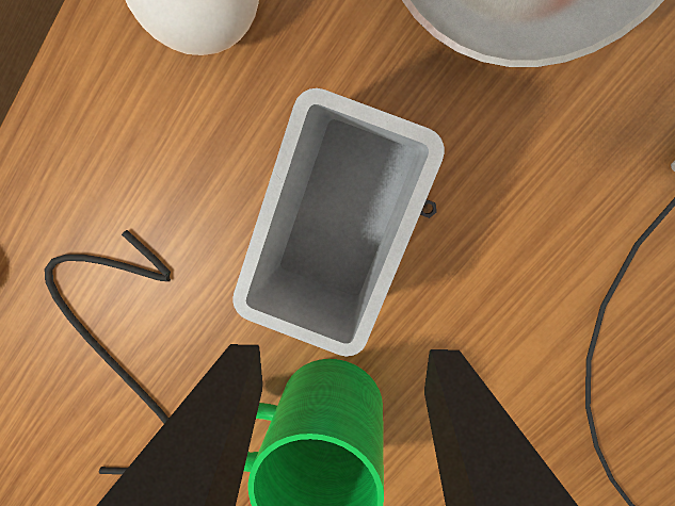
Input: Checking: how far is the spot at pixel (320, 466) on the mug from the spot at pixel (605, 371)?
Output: approximately 19.3 cm
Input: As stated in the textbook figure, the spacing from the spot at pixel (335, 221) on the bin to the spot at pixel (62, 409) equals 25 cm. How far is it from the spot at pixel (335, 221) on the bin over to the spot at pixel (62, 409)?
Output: 25 cm
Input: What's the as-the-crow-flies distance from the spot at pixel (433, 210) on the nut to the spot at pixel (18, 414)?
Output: approximately 33.9 cm
